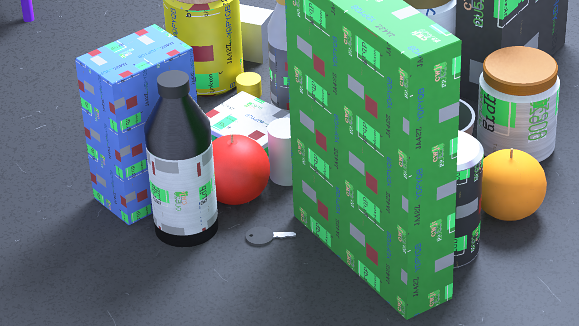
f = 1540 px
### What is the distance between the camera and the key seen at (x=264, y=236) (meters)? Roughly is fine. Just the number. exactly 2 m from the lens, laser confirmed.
2

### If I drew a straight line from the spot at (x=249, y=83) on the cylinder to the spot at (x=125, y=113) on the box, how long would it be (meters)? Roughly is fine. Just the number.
0.4

